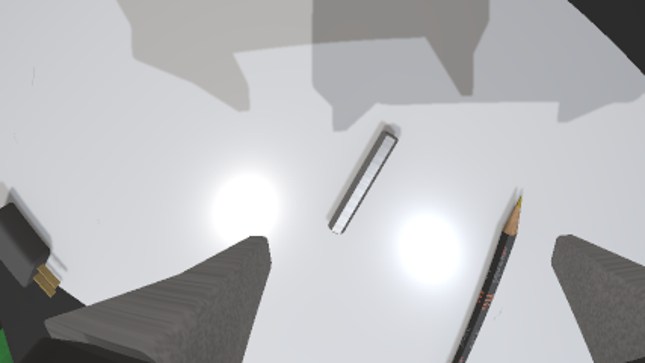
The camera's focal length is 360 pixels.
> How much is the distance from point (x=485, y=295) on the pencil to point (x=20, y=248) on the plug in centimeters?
27.3cm.
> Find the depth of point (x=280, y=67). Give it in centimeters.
14.5cm.
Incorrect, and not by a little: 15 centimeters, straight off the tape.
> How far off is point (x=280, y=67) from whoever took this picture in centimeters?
15cm.
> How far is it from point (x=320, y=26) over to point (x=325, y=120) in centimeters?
4cm.
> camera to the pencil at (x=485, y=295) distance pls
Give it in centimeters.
17.4cm.
